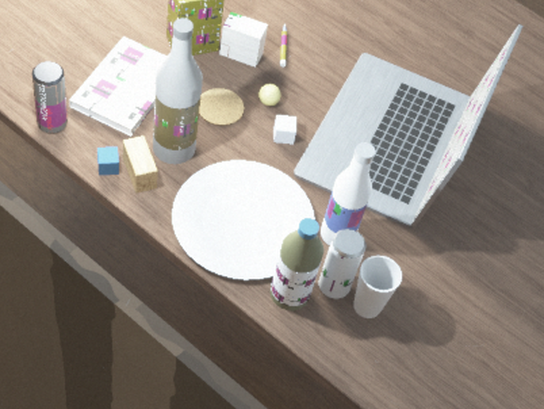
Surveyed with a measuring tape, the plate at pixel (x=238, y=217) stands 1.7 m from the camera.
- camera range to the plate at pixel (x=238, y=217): 1.7 m
